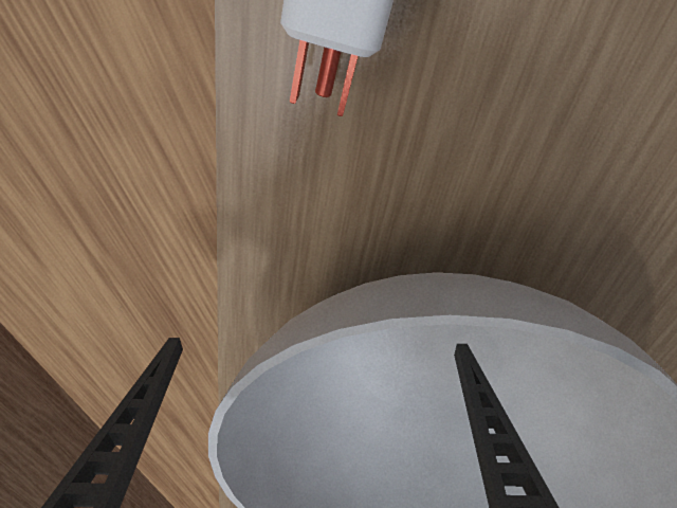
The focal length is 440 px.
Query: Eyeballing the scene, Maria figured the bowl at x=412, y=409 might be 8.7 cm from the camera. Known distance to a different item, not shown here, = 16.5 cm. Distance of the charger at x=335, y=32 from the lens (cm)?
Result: About 9.7 cm.
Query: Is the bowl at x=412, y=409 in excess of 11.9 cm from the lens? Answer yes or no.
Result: Yes.
